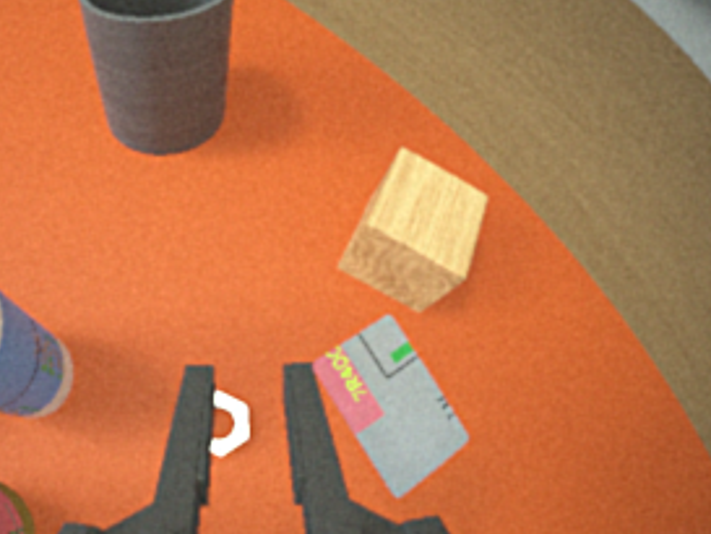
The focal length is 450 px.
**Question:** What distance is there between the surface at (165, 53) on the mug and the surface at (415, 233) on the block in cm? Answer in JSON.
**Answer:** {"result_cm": 14.5}

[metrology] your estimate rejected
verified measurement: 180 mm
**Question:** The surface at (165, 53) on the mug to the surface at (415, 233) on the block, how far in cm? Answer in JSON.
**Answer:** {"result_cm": 18}

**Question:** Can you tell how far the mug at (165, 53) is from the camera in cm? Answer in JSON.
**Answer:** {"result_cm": 22}

